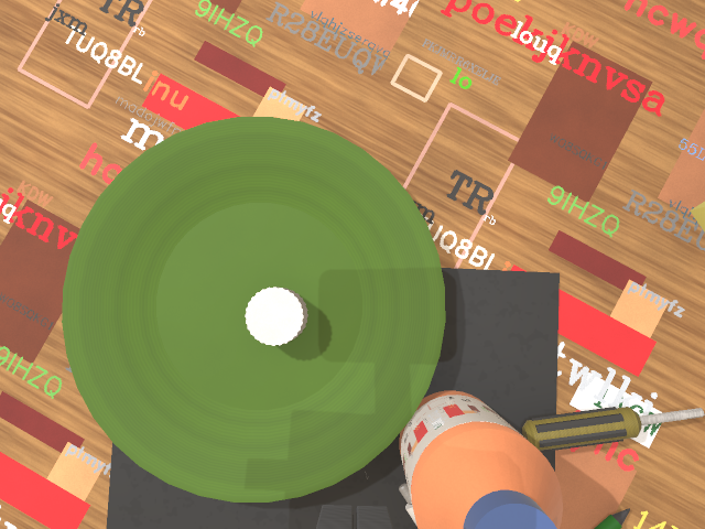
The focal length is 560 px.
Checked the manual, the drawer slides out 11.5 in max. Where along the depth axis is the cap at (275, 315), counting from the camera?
11.7 in.
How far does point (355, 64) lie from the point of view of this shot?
13.2 in.
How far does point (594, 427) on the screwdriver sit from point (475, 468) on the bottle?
4.9 in.
